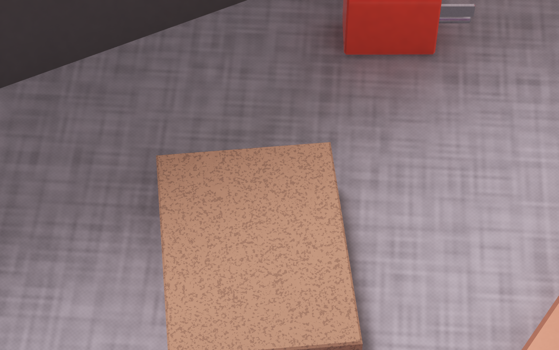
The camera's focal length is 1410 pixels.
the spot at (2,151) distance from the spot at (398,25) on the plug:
0.18 metres.
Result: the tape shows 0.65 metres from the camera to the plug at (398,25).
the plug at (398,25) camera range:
0.65 metres.
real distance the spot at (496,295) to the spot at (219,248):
0.12 metres.
